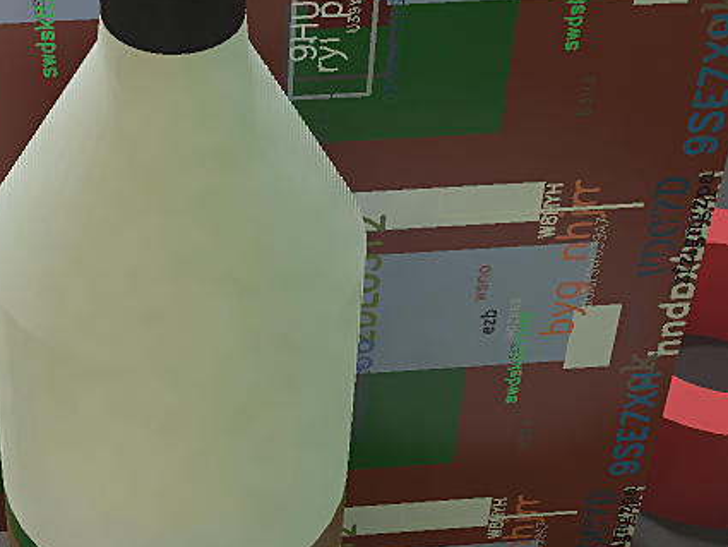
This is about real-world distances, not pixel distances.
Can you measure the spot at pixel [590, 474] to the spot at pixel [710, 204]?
Around 4.3in.

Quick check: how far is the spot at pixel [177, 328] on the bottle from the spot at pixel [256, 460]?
~1.8in

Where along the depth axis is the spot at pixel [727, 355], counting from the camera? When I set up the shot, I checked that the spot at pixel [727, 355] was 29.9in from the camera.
It's 29.9in away.

